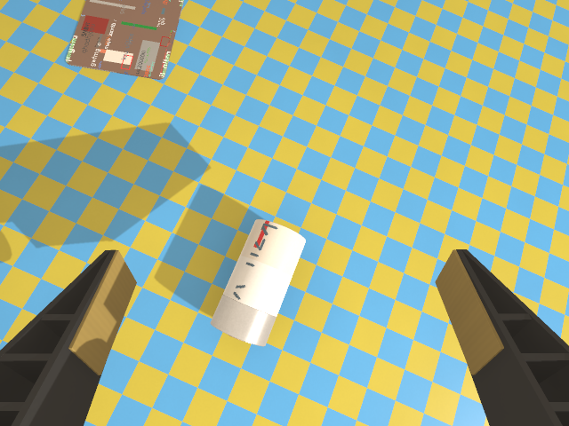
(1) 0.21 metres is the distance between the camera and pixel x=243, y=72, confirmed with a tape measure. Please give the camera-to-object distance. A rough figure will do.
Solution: No need to estimate: it's 0.21 metres.
